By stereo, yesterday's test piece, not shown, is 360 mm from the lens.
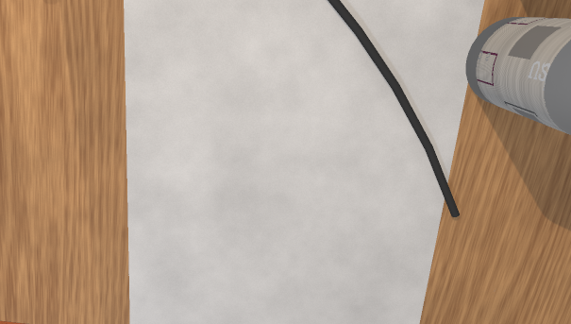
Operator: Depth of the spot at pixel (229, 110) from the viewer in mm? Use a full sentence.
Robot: The camera depth at the spot at pixel (229, 110) is 320 mm.
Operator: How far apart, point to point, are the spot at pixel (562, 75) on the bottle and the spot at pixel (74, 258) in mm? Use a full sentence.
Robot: Measured point to point, the spot at pixel (562, 75) on the bottle and the spot at pixel (74, 258) are 330 mm apart.
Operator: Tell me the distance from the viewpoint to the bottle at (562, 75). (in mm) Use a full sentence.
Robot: In camera coordinates, the bottle at (562, 75) has a depth of 230 mm.
